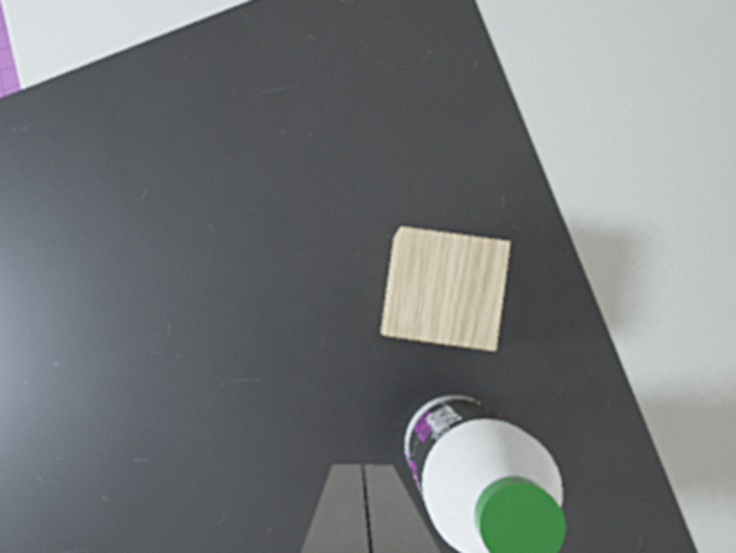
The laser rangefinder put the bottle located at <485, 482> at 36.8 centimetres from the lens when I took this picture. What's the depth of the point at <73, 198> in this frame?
55.6 centimetres
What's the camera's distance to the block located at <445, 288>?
49 centimetres
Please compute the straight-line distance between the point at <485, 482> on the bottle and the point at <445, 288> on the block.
15.2 centimetres
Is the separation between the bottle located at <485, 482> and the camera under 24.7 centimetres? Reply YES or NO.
NO
